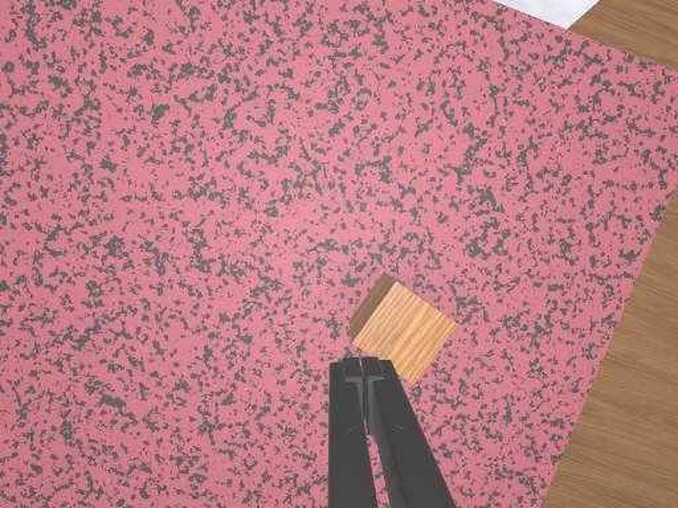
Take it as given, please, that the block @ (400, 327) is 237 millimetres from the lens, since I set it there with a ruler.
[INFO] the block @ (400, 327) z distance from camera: 237 millimetres.
